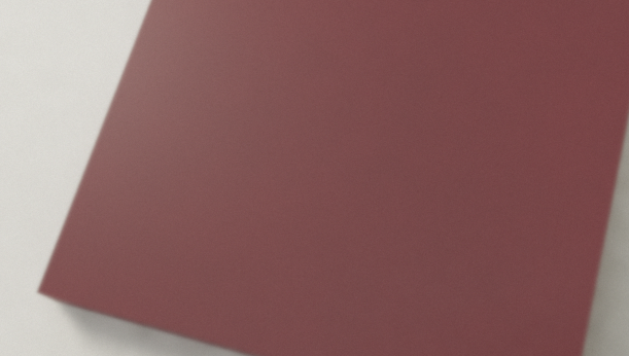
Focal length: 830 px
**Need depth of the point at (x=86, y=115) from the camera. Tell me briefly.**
Looks like 7 in.

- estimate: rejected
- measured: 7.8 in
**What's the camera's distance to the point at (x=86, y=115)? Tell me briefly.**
Depth: 7.8 in.

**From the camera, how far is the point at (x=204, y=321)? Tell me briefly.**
It's 6.4 in away.

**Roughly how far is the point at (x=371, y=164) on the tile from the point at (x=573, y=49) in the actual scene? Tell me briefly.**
It comes to 1.8 in.

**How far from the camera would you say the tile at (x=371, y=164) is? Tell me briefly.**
The depth is 6.5 in.

